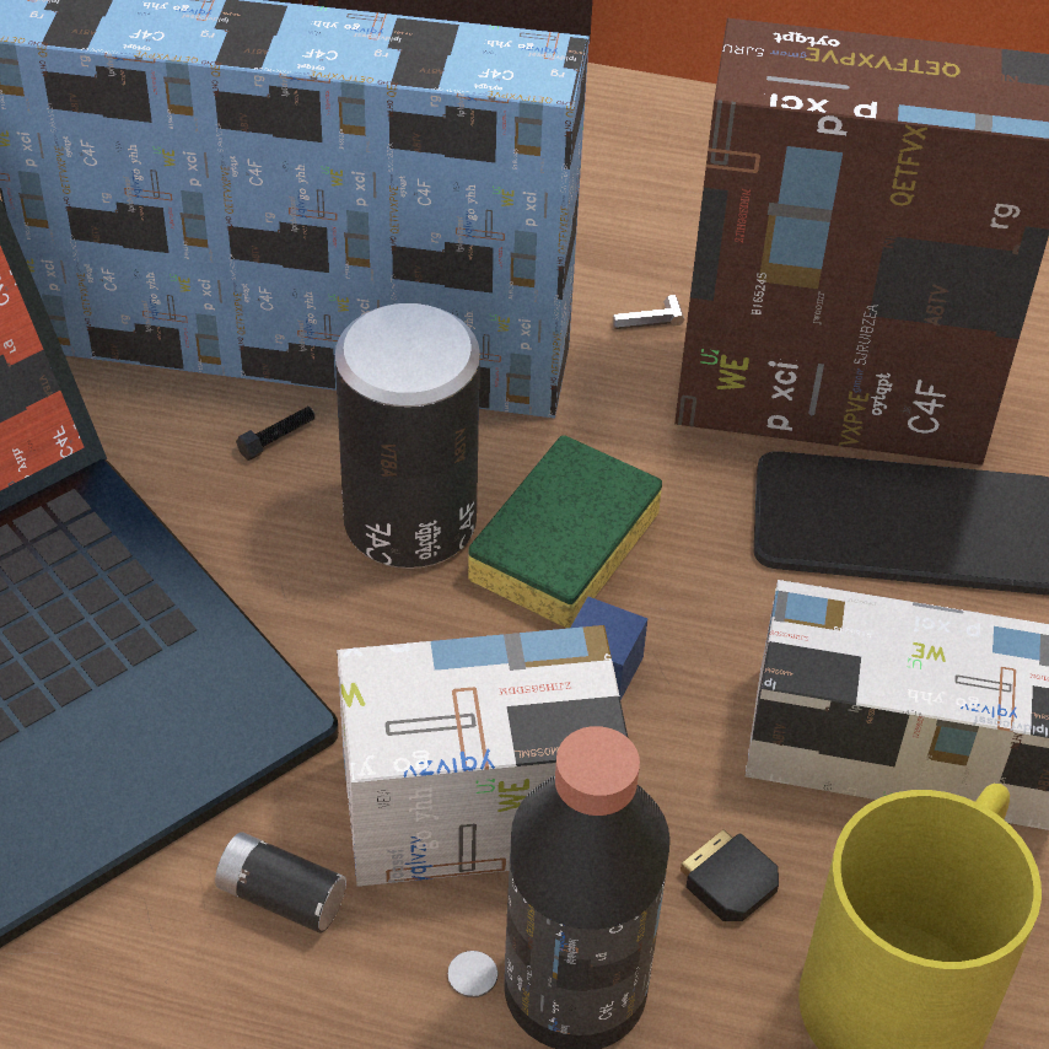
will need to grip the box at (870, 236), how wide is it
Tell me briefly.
Close to 15.8cm.
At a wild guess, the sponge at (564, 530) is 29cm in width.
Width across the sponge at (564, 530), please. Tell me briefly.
6.3cm wide.
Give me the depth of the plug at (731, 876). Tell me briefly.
Approximately 91cm.
